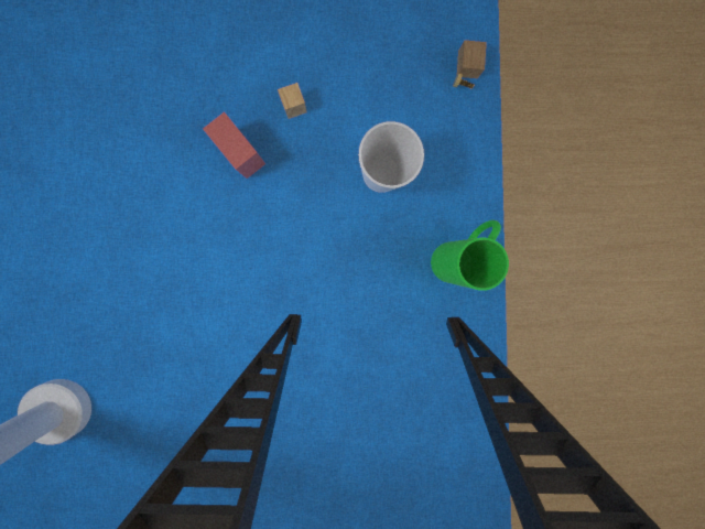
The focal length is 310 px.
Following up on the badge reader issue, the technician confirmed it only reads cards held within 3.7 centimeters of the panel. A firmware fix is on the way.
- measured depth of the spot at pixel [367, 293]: 48.2 centimeters
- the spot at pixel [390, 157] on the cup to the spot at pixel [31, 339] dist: 60.5 centimeters
